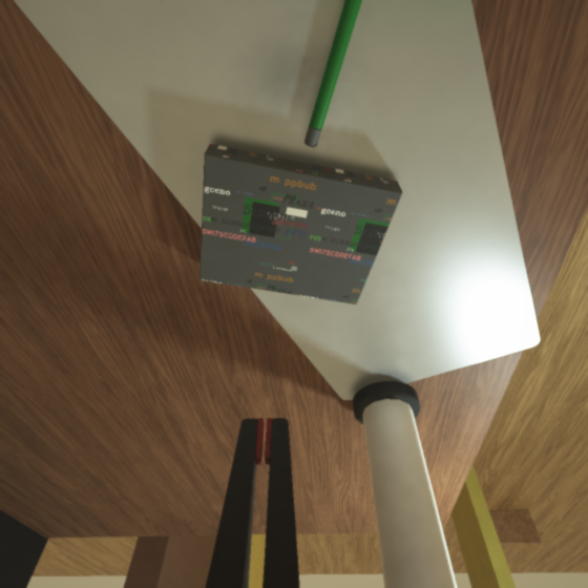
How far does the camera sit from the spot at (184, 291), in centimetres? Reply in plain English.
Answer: About 39.6 cm.
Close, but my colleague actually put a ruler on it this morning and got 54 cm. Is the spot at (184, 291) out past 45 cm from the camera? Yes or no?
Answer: yes
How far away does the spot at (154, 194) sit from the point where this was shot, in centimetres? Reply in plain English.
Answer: 44.2 cm from the camera.
